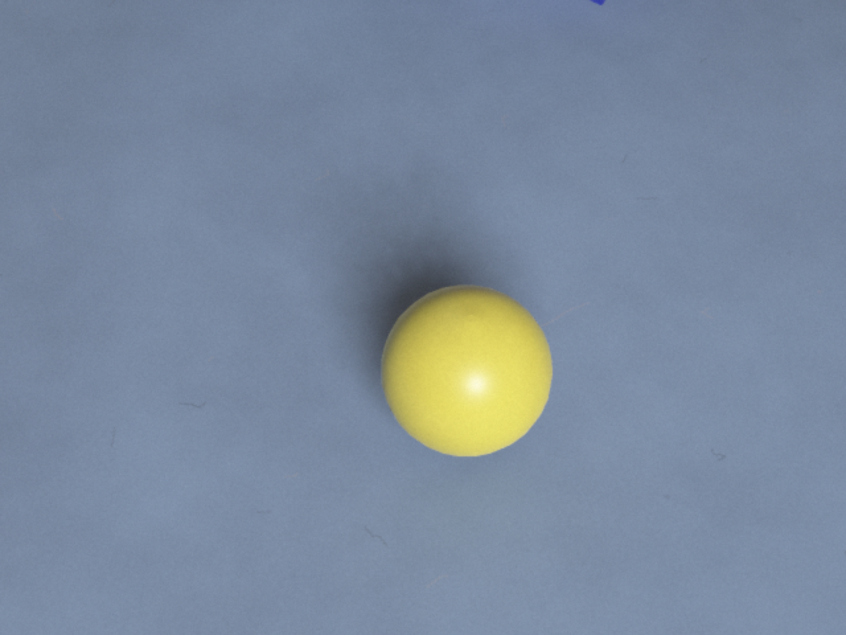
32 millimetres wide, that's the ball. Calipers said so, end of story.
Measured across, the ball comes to 32 millimetres.
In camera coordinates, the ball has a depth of 257 millimetres.
